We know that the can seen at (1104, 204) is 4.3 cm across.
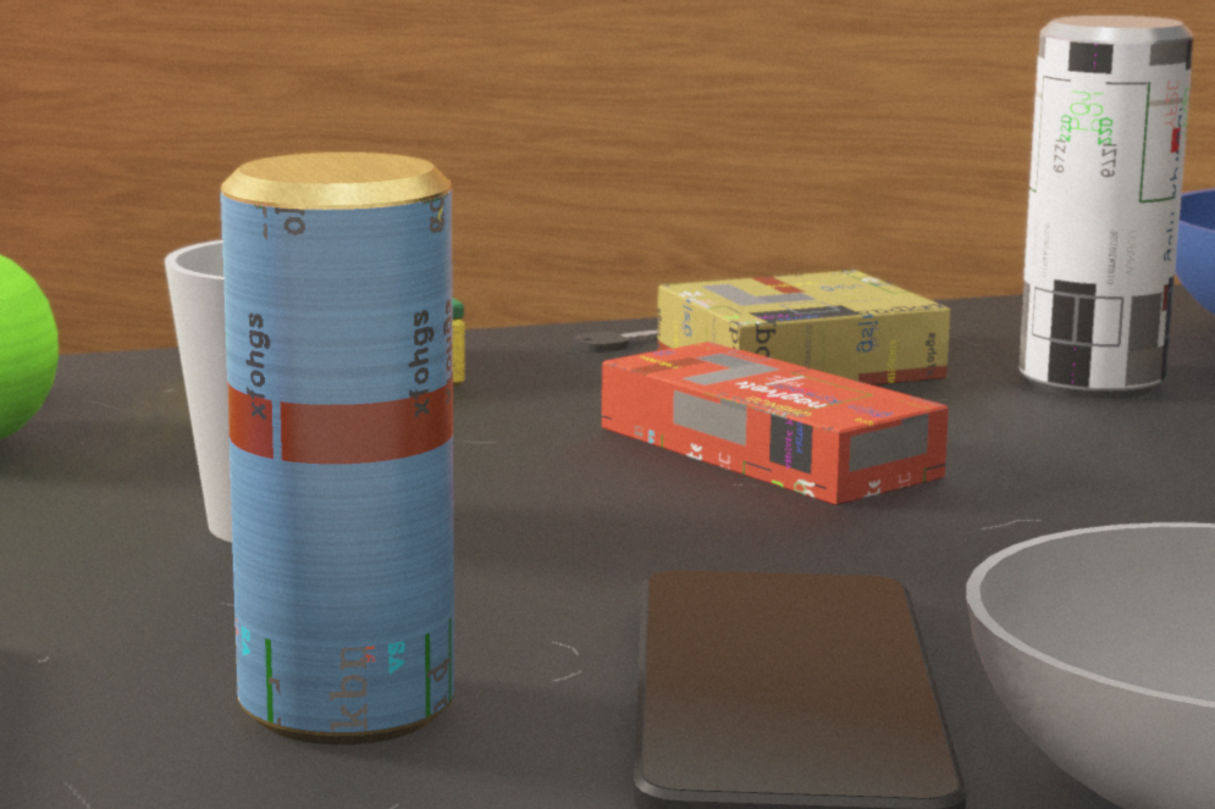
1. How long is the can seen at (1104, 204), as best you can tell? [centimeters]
Roughly 11.2 cm
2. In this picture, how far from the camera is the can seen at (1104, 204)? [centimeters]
Roughly 68.1 cm
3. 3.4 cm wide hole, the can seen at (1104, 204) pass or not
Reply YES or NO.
NO
